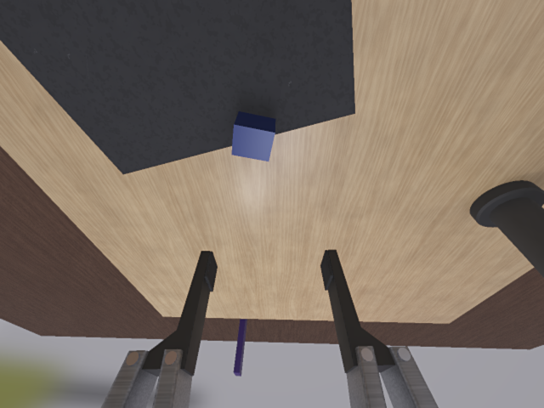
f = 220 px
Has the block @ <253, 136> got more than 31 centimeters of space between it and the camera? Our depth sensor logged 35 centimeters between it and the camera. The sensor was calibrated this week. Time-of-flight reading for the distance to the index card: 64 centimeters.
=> yes
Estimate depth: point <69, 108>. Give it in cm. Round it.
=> The camera depth at point <69, 108> is 38 centimeters.
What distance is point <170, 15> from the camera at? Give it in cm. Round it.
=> The z-distance from the camera to point <170, 15> is 29 centimeters.
